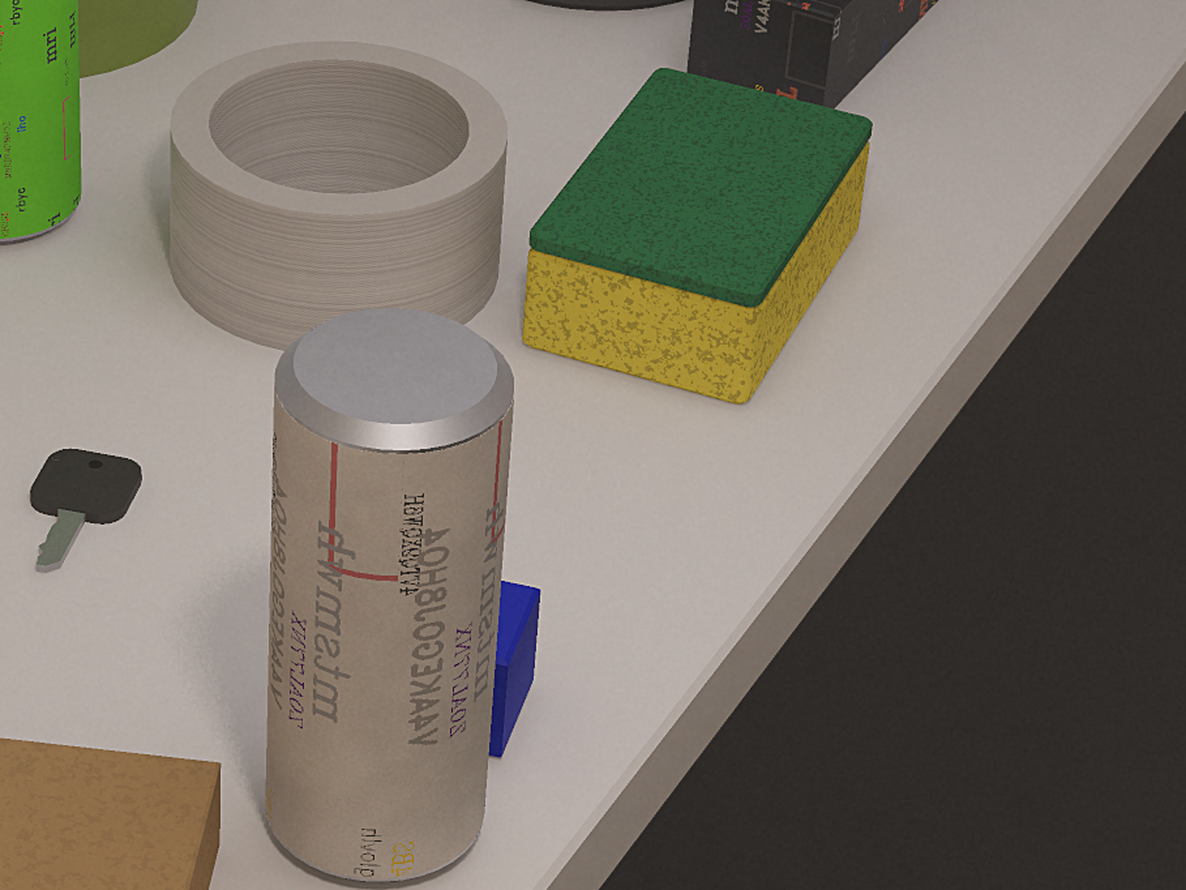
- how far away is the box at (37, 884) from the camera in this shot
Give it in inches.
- Approximately 31.1 inches
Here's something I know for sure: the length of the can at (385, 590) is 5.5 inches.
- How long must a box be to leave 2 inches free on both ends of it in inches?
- 9.5 inches
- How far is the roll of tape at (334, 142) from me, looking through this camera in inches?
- Approximately 42.2 inches
